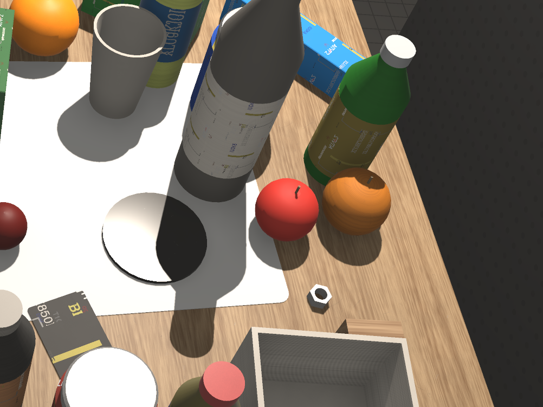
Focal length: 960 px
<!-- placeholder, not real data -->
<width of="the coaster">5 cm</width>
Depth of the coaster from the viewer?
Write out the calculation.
Actual span ≈ 10.0 cm
Edge pixels: (104, 221), (204, 254)
Span in pixels = √((204 − 104)² + (254 − 221)²) = 105 px
Depth = focal length × actual span / span in pixels = 960 × 10.0 / 105 = 91.4 cm
